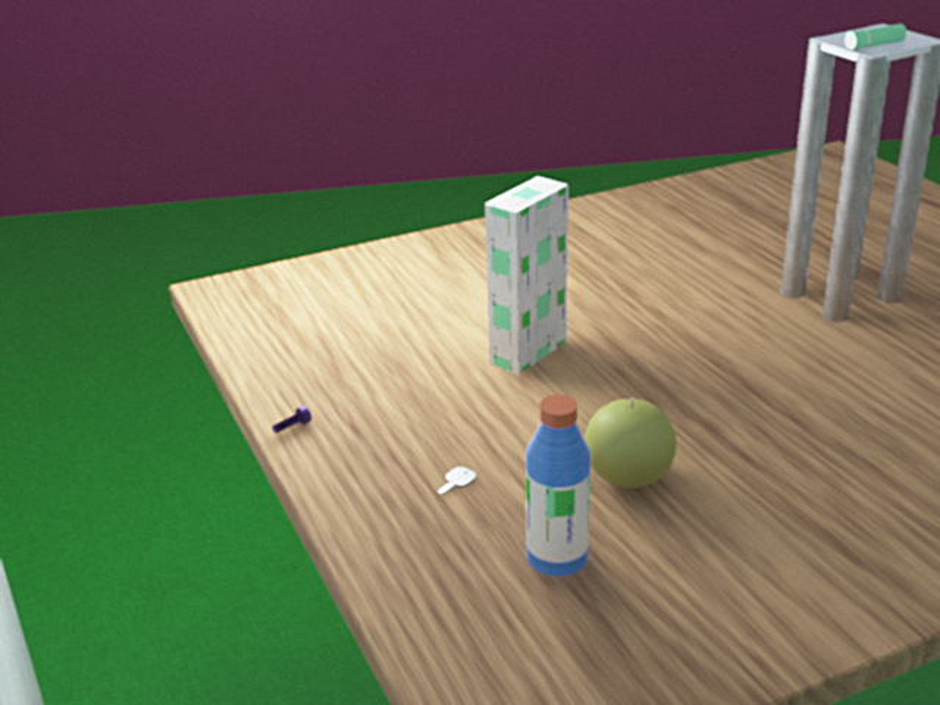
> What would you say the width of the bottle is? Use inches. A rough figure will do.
2 in
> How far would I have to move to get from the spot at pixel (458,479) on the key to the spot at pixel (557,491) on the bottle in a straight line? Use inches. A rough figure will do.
7 in
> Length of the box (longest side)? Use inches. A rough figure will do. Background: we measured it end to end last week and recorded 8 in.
8 in
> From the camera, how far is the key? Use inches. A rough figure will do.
44 in
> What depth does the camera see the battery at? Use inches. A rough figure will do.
49 in
